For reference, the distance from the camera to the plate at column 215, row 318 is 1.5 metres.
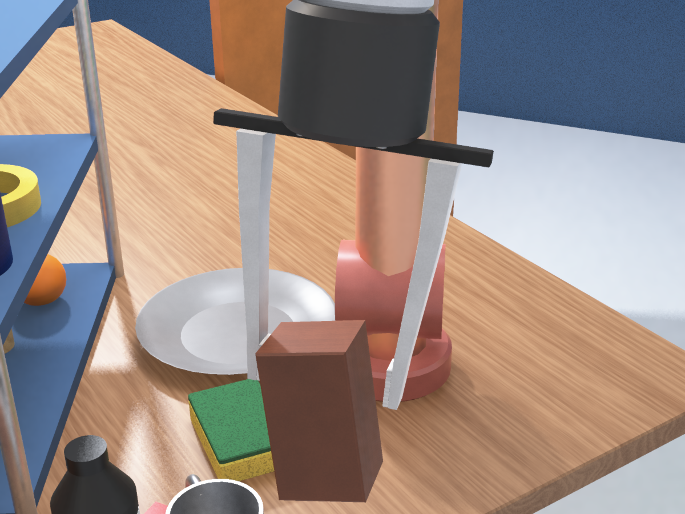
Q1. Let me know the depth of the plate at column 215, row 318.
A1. 1.5 metres, as you mentioned.

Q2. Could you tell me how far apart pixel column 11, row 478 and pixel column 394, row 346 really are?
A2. 0.503 metres

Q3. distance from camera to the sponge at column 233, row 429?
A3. That's 1.208 metres.

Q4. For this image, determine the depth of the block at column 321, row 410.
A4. It's 0.595 metres away.

